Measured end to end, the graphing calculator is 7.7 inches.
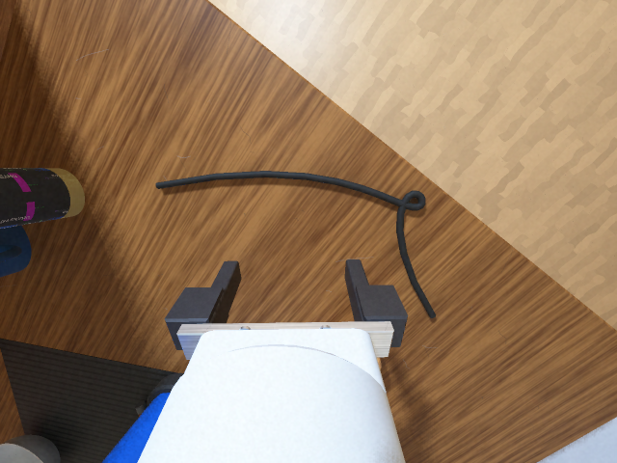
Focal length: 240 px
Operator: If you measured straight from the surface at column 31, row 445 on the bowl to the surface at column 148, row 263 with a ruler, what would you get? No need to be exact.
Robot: approx 14 inches
